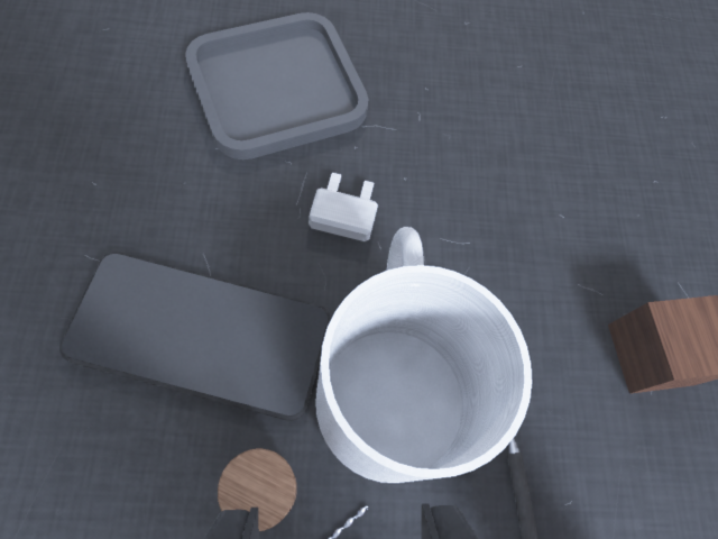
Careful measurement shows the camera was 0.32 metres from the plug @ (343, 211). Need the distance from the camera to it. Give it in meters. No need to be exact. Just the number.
0.32
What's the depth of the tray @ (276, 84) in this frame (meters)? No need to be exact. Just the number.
0.36
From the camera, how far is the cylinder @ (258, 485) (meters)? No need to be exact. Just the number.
0.22
